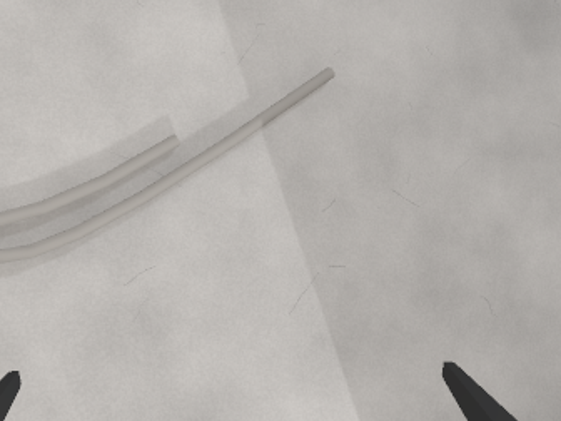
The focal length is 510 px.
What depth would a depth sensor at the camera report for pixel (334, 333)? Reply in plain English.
Approximately 0.172 metres.
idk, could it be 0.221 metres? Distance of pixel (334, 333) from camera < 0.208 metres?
yes
